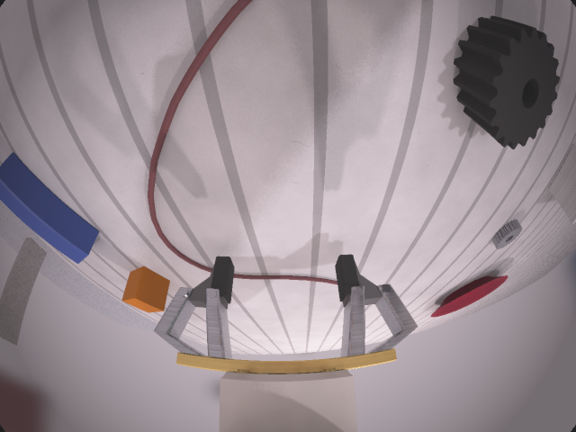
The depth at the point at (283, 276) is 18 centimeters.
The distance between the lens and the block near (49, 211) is 9 centimeters.
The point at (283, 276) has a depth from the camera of 18 centimeters.
